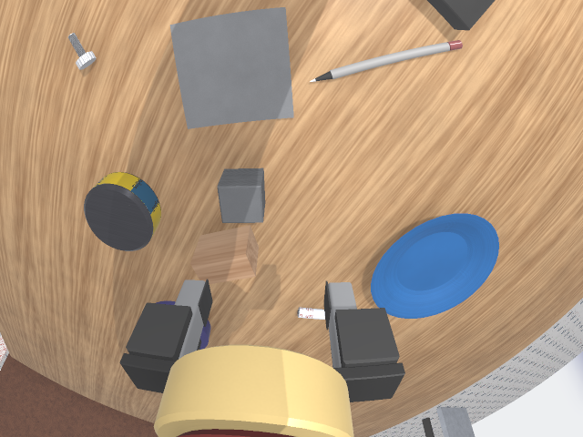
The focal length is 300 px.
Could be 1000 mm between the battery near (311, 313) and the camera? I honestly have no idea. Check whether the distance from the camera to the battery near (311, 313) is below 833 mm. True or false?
True

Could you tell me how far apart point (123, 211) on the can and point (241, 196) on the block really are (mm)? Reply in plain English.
Estimated: 125 mm.

